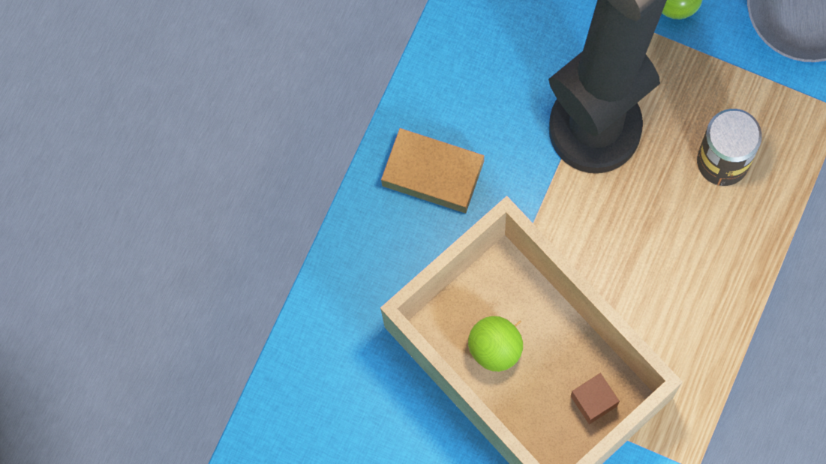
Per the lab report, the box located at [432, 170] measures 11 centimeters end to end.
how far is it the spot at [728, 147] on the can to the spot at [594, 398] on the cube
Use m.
Straight line: 0.33 meters.
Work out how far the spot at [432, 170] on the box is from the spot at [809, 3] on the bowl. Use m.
Straight line: 0.52 meters.
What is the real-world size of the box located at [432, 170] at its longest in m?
0.11 meters, as you mentioned.
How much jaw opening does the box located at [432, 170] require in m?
0.07 meters
